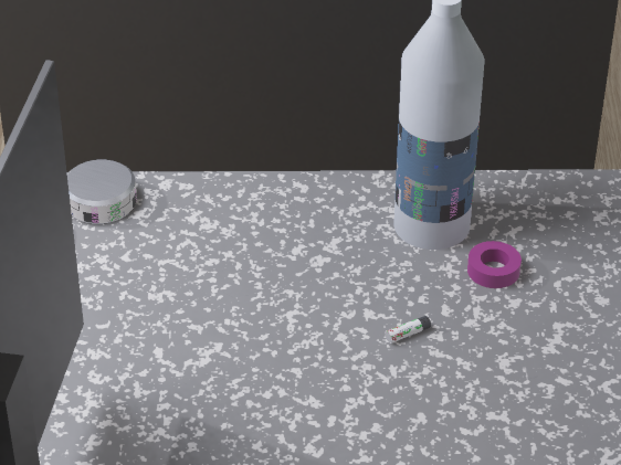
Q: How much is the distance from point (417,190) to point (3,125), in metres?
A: about 0.8 metres
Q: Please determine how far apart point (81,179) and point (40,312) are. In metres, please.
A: about 0.5 metres
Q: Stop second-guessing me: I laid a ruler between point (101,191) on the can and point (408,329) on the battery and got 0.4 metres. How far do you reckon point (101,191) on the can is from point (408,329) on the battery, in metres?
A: 0.4 metres
